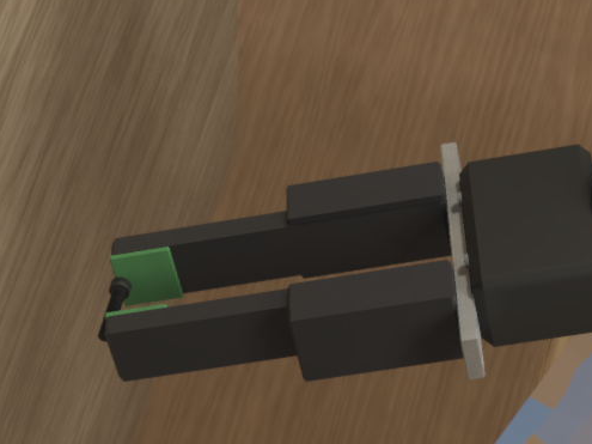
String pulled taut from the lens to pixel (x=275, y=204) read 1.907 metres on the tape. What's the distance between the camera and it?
1.907 metres
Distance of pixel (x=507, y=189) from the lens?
Roughly 0.784 metres
